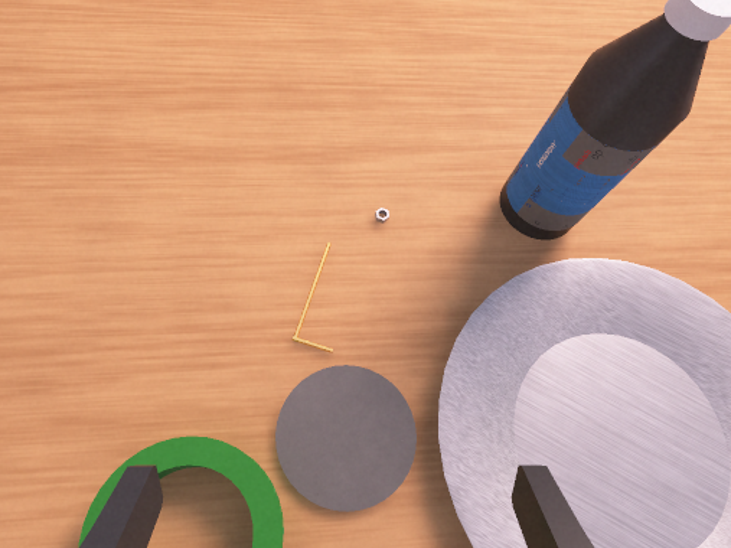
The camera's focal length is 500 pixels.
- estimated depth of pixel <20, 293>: 0.327 meters
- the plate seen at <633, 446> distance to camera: 0.333 meters
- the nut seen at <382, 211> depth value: 0.384 meters
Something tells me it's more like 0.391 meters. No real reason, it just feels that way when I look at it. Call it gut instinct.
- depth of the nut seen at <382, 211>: 0.384 meters
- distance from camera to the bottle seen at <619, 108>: 0.278 meters
